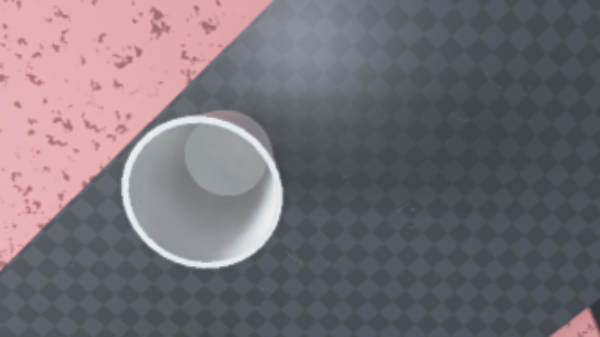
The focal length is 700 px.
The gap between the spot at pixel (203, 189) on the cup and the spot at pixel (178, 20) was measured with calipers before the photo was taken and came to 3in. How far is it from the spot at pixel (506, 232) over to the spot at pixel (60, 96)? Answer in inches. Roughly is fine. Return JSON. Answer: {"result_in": 9}
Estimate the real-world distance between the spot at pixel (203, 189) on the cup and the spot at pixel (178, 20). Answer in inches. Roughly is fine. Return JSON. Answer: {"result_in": 3}
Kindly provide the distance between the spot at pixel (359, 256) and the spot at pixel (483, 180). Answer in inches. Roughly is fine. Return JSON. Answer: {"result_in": 3}
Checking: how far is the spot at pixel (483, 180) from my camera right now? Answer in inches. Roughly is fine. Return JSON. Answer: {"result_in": 13}
